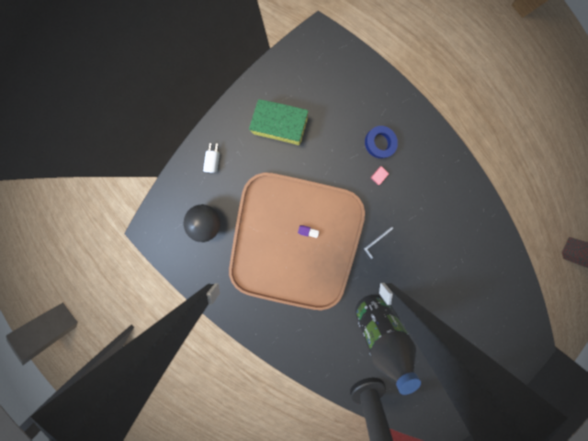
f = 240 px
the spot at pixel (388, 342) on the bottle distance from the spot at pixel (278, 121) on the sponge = 37.3 cm.
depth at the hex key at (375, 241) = 41.7 cm.
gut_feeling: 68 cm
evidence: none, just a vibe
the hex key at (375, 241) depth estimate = 41.7 cm.
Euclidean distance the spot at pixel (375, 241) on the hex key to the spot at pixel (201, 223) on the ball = 30.3 cm.
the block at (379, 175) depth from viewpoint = 39.4 cm.
